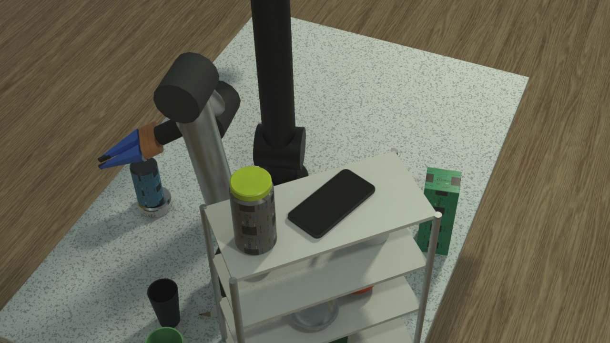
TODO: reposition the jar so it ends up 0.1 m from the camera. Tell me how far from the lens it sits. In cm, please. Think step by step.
Real size ≈ 7.1 cm
Edge pixels: (231, 212), (275, 209)
Size in the image = √((275 − 231)² + (212 − 209)²) = 44 px
Focal length ≈ 780 px
Distance = focal length × real size / size in the image = 780 × 7.1 / 44 = 125.9 cm
